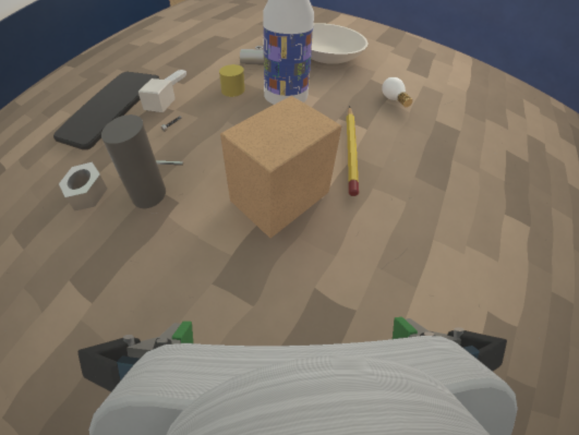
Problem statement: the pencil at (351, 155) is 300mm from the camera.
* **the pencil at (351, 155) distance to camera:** 300mm.
